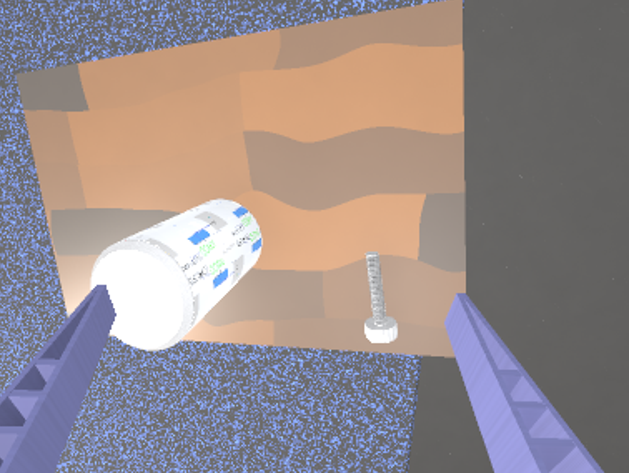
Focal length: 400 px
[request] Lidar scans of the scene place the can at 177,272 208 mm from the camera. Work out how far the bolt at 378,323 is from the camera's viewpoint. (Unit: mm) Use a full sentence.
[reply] The camera sees the bolt at 378,323 at a depth of 308 mm.
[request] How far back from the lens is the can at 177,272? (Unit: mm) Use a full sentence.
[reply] Relative to the camera, the can at 177,272 sits at a depth of 208 mm.
